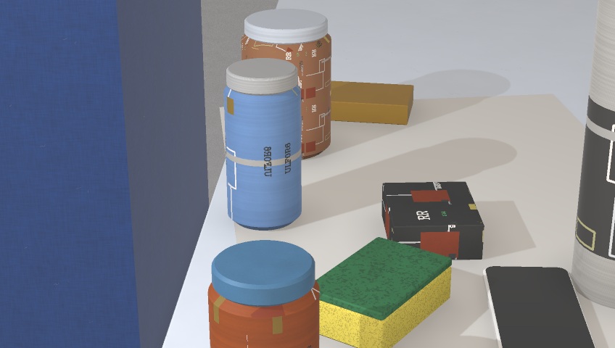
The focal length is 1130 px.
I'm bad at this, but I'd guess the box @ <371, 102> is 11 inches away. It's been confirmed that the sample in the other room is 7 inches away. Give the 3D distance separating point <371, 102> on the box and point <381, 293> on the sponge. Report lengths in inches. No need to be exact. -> 18 inches
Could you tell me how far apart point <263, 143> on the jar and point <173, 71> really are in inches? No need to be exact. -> 53 inches
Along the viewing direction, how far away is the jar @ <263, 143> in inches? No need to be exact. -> 37 inches
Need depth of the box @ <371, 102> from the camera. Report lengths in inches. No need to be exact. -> 48 inches
